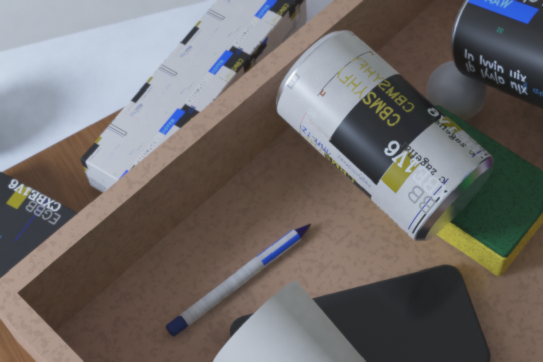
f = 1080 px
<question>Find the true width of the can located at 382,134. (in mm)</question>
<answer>About 64 mm across.</answer>
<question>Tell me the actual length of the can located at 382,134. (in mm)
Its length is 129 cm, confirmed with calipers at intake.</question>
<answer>I think there's been a mix-up: it looks like 129 mm, not 129 cm.</answer>
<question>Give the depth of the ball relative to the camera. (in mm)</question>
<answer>The ball sits about 700 mm away.</answer>
